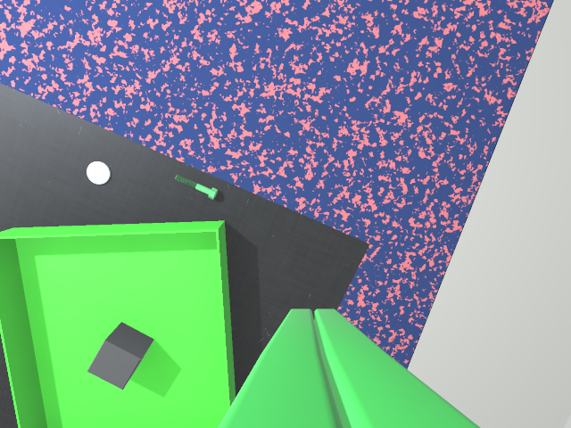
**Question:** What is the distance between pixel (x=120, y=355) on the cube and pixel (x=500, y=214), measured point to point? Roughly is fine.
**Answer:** About 131 centimetres.

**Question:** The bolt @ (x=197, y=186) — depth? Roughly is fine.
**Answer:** About 35 centimetres.

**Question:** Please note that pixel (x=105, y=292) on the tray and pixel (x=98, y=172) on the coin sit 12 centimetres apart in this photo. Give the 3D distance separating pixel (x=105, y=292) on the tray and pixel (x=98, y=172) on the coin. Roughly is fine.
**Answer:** 12 centimetres.

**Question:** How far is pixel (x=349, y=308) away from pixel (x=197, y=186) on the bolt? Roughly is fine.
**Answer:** About 20 centimetres.

